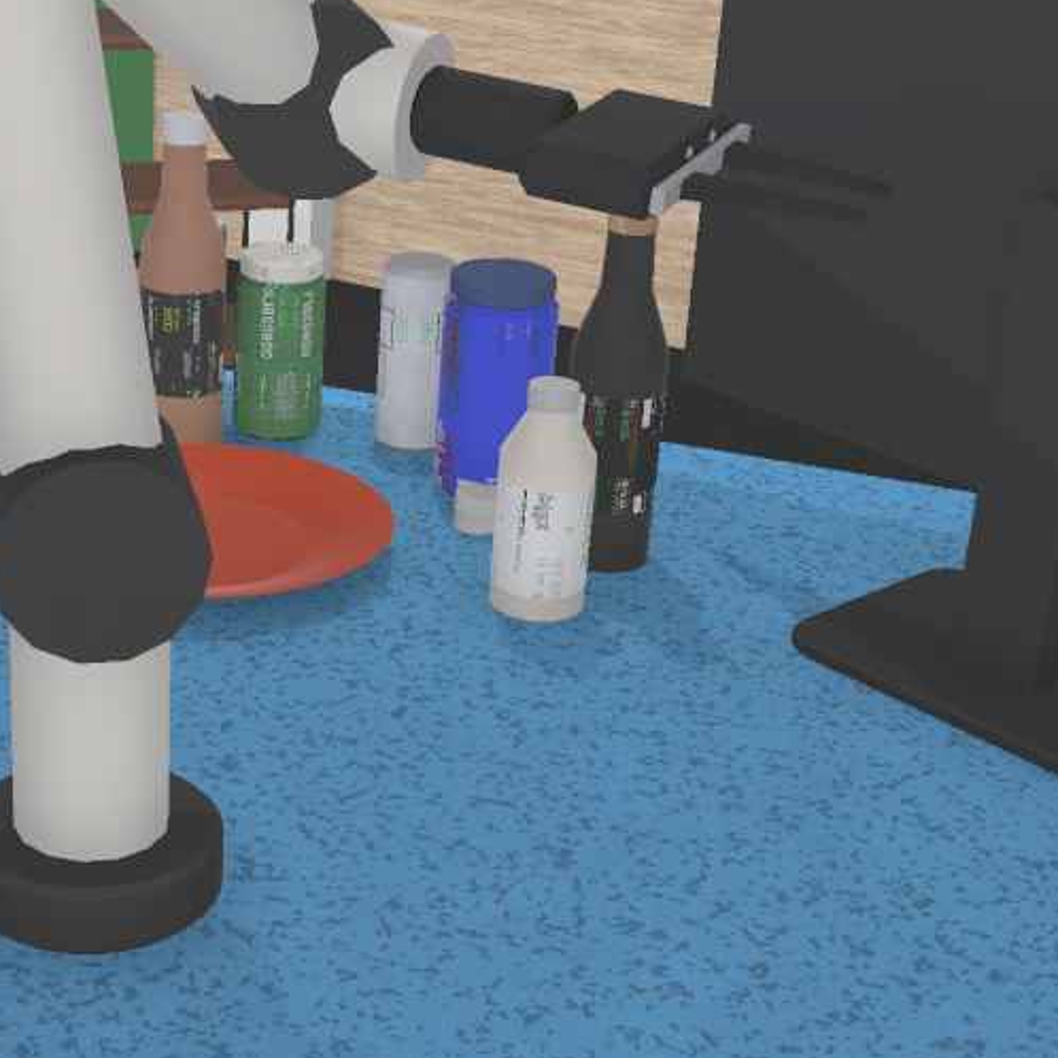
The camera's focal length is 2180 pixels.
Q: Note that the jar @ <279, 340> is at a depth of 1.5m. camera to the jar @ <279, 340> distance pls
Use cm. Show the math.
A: Distance ≈ 150.0 cm (as stated)
There's nothing to calculate: the depth is 150.0 cm.
